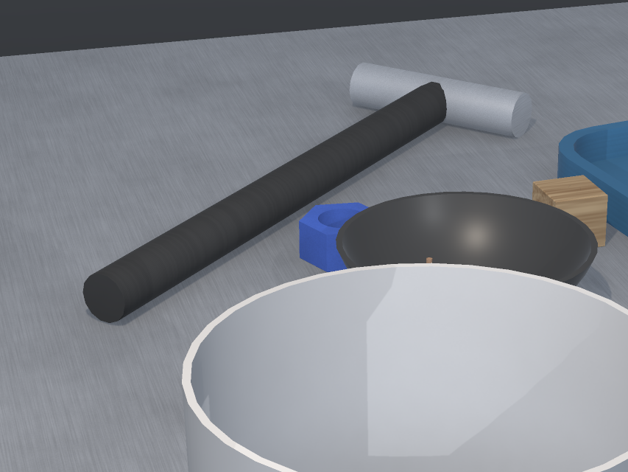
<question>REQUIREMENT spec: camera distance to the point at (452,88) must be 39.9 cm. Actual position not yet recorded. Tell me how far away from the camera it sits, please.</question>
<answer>It's about 111.9 cm away.</answer>
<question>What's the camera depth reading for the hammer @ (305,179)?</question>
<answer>Somewhere near 100.1 cm.</answer>
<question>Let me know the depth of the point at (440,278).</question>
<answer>It's roughly 71.9 cm from the lens.</answer>
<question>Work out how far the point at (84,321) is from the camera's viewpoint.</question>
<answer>It's about 89.4 cm away.</answer>
